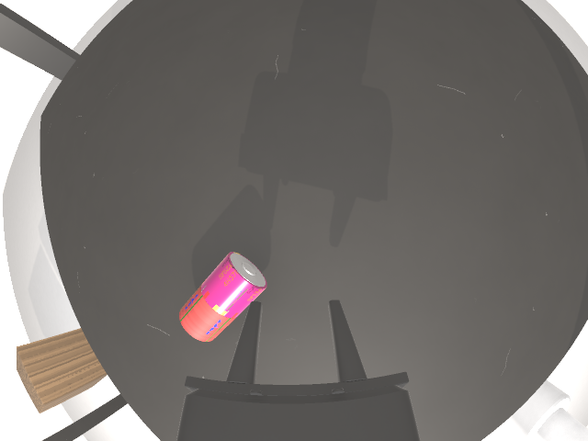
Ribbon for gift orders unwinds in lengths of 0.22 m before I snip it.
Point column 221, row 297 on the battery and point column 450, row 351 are 0.176 m apart.
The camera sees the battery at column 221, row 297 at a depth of 0.132 m.
